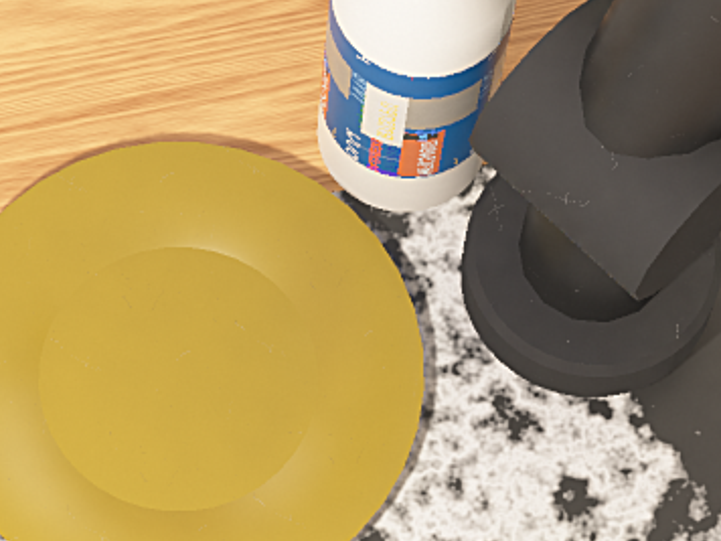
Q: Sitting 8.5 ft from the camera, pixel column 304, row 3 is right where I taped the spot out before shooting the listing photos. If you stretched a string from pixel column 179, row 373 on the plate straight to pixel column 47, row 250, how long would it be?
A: roughly 0.4 ft
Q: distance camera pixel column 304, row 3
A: 8.5 ft
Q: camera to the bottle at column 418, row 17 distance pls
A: roughly 7.5 ft
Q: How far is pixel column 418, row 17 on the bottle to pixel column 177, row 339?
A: roughly 1 ft
